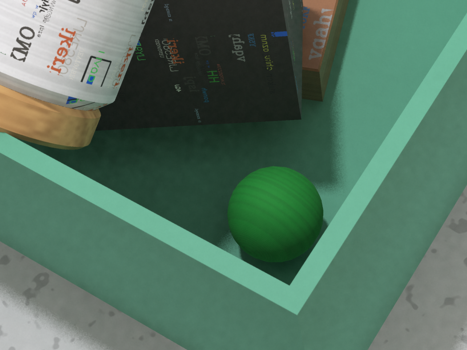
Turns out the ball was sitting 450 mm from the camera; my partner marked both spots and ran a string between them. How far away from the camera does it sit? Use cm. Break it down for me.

Depth = 45.0 cm (as stated)
Answer: 45.0 cm
